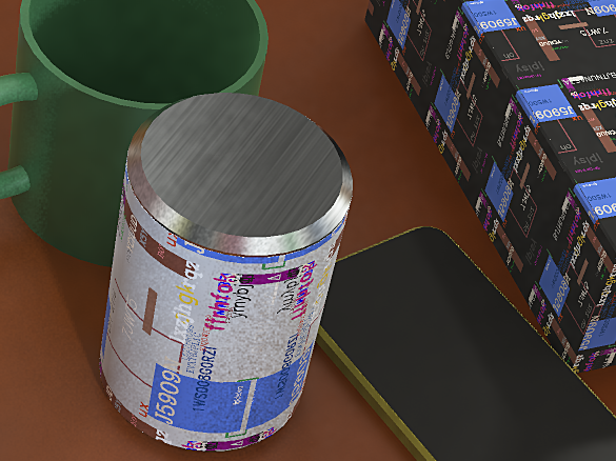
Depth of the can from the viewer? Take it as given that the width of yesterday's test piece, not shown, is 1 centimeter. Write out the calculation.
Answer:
Real size ≈ 7.2 cm
Endpoints: (113, 257), (328, 288)
Apparent size = √((328 - 113)² + (288 - 257)²) = 217 px
Focal length ≈ 2090 px
Depth = focal length · real size / apparent size = 2090 · 7.2 / 217 = 69.3 cm
